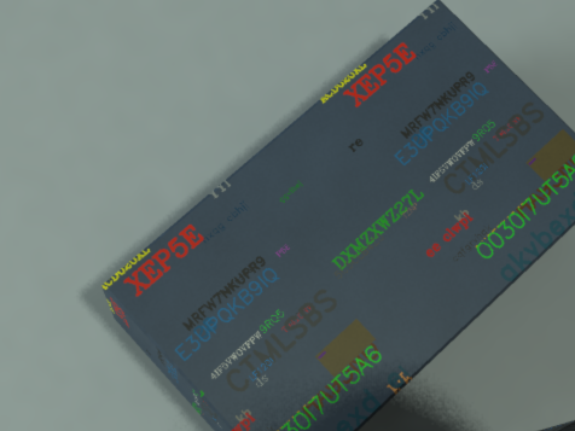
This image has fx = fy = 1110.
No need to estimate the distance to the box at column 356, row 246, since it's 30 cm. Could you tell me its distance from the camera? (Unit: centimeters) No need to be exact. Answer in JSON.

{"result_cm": 30}

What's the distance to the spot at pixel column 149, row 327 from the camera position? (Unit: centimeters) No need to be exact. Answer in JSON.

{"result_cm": 29}

